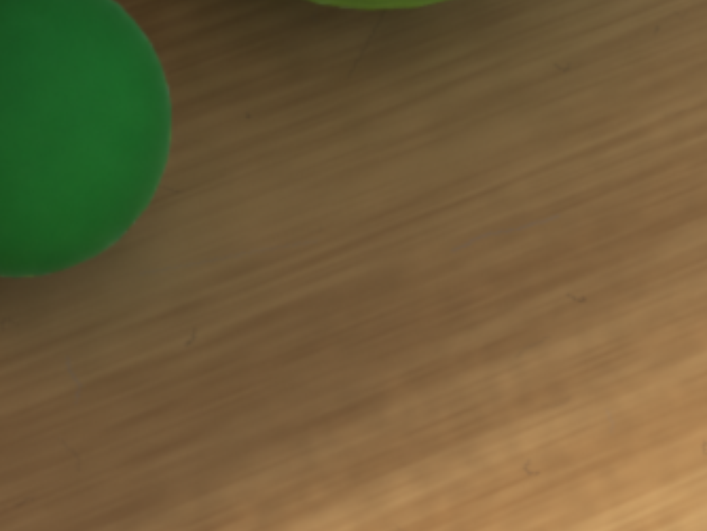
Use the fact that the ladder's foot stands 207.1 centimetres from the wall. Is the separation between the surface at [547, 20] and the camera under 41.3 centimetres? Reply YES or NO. NO.
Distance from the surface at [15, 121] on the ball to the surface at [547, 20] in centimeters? Approximately 10.5 centimetres.
